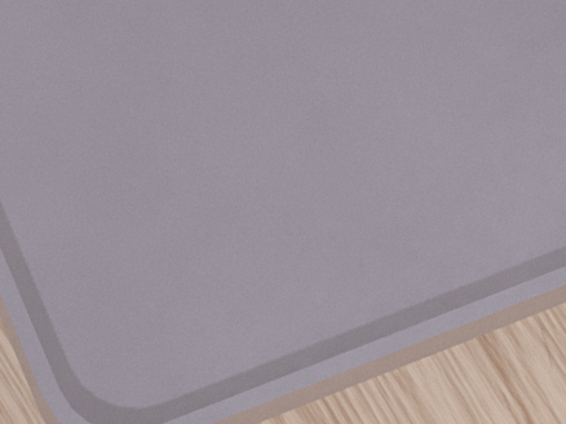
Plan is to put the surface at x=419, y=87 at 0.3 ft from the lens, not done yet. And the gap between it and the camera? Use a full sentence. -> The range from the camera to the surface at x=419, y=87 is 5.4 ft.
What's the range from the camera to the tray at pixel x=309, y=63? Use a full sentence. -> In camera coordinates, the tray at pixel x=309, y=63 has a depth of 5.4 ft.
